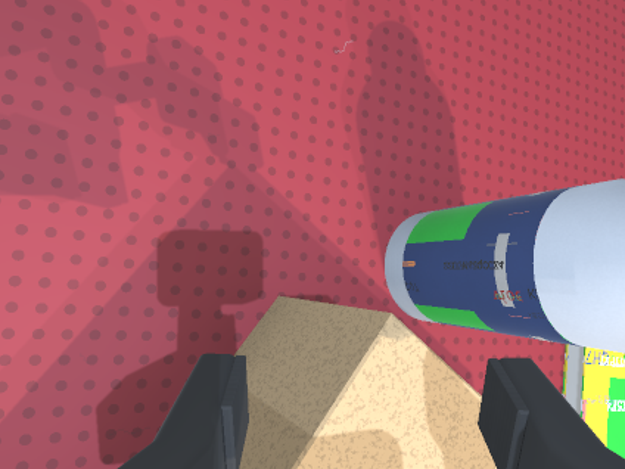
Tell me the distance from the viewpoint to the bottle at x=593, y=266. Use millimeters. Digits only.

132

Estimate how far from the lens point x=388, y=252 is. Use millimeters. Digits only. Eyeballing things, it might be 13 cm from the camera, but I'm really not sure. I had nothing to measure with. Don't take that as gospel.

224

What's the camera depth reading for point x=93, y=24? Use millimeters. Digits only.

178

